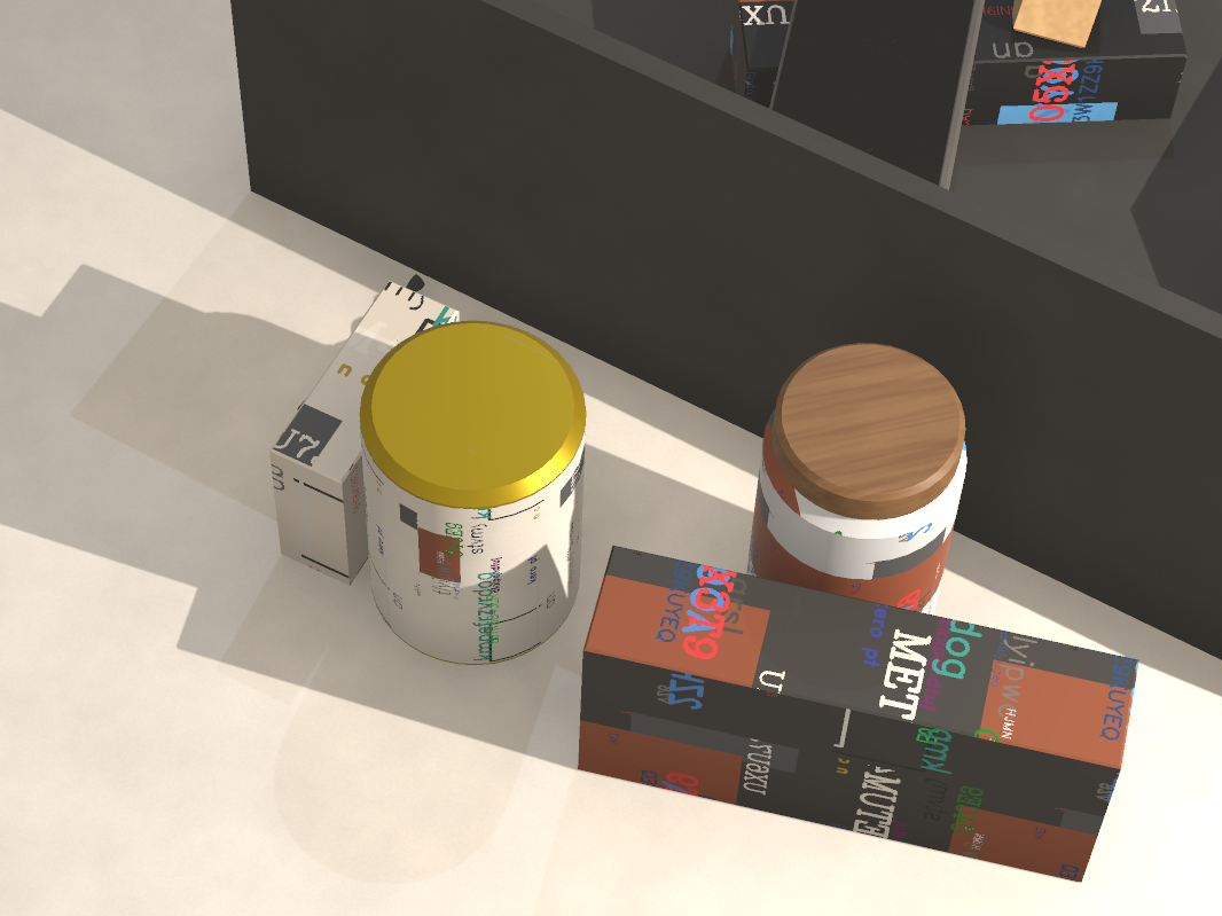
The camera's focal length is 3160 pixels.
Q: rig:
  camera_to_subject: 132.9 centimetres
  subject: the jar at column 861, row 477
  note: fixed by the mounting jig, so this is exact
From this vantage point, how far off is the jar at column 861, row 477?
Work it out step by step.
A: Depth = 132.9 cm (from the question)
So the depth is 132.9 cm.
